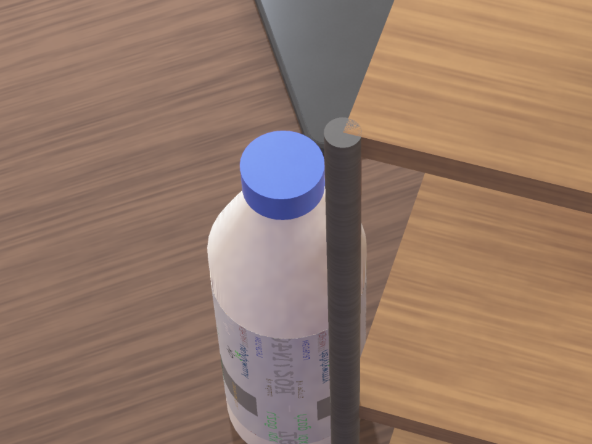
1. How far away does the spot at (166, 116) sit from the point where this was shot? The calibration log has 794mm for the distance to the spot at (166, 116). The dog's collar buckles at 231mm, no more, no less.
794mm, as you mentioned.
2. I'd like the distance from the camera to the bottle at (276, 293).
The camera is 593mm from the bottle at (276, 293).
